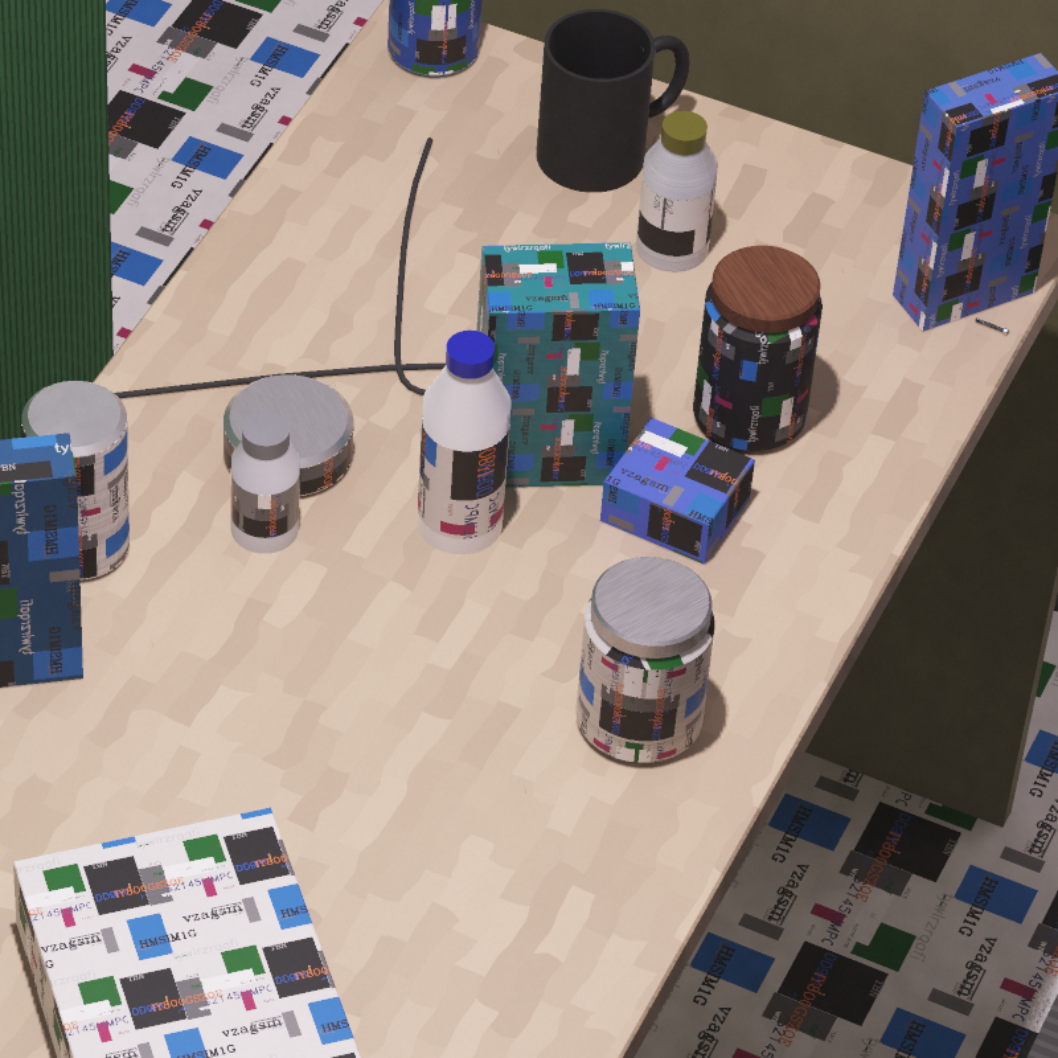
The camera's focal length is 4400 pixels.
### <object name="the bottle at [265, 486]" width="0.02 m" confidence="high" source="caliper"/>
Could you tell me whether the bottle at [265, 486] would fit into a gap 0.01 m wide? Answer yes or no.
No

